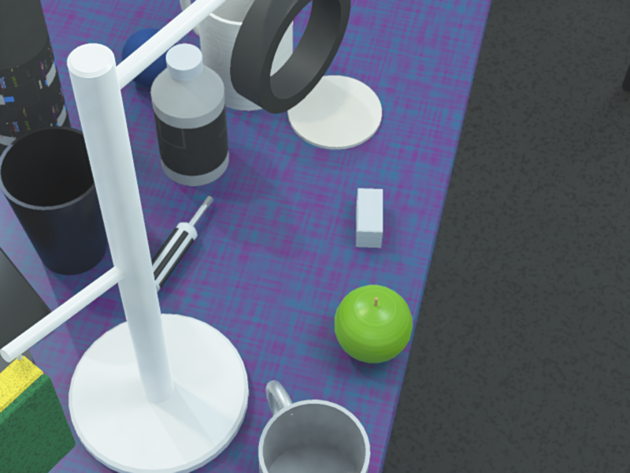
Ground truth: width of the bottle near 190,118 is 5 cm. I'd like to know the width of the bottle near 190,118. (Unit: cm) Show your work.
True size = 5.0 cm (as stated)
There's nothing to calculate: the width is 5.0 cm.
